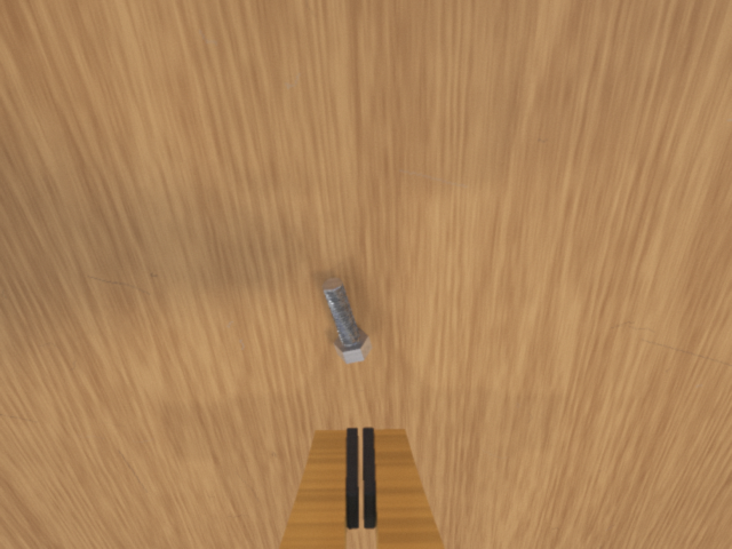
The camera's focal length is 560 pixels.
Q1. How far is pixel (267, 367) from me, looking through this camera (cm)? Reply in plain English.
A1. Its depth is about 17.9 centimeters.

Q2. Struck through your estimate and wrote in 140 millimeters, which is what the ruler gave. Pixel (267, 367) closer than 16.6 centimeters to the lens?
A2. yes

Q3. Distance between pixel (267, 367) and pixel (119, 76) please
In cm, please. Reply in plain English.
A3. 7.4 centimeters

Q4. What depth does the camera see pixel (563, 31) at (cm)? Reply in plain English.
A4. It's 9.6 centimeters away.

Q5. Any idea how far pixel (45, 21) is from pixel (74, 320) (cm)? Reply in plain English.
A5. 6.5 centimeters

